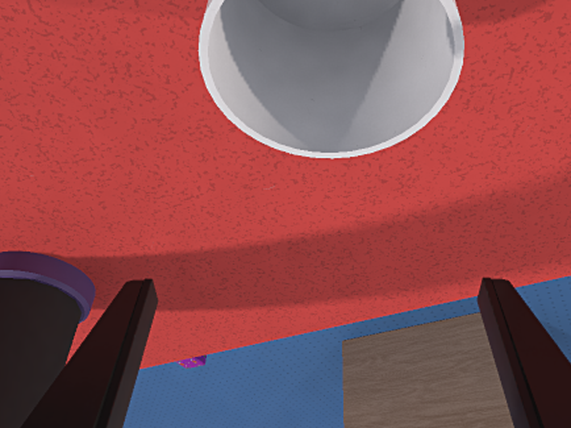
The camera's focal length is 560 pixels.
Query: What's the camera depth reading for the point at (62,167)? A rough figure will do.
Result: 36 cm.
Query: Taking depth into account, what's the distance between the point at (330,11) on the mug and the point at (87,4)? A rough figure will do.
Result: 12 cm.
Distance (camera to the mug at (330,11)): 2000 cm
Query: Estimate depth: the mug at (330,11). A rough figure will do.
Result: About 26 cm, going by the photo. Is 2000 cm a typo?
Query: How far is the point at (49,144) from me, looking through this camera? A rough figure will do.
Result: 34 cm.
